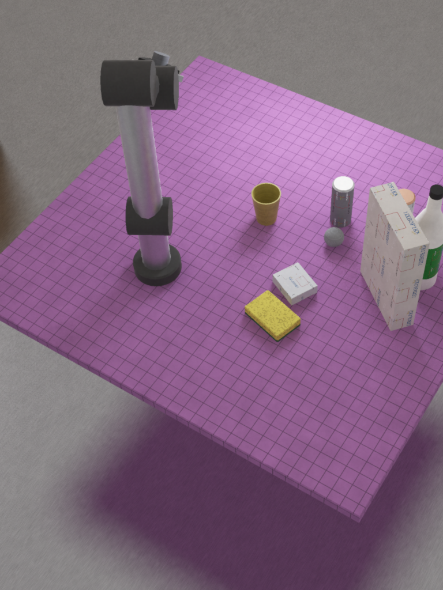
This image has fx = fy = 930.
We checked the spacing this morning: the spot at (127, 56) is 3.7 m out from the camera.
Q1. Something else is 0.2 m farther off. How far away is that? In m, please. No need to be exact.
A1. 3.9 m

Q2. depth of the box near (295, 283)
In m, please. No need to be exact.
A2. about 2.2 m

